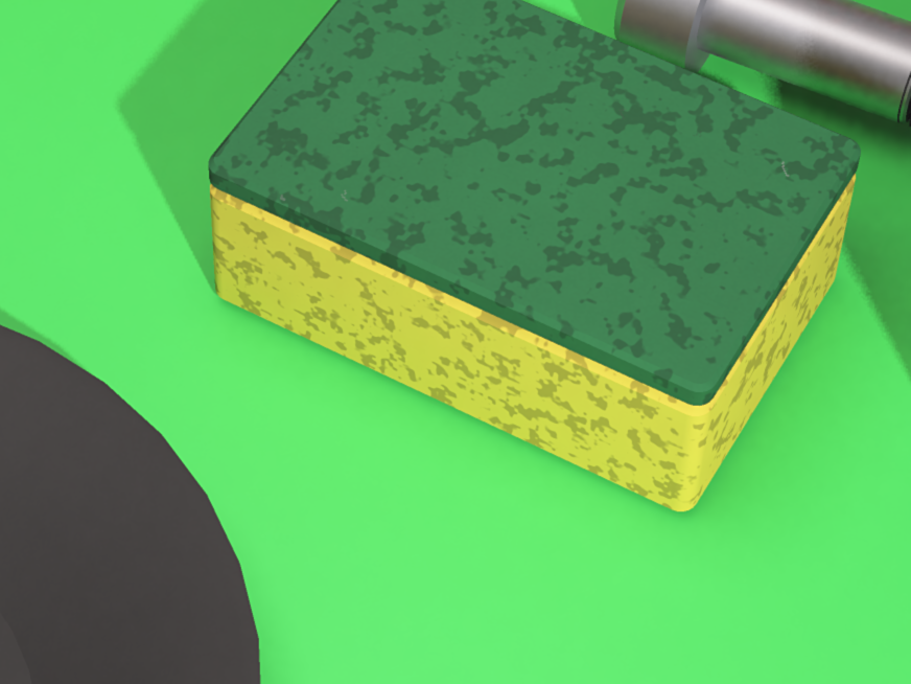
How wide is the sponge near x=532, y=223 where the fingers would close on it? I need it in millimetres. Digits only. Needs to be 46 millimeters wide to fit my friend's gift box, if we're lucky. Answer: 75
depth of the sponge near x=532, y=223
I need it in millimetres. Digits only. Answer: 533
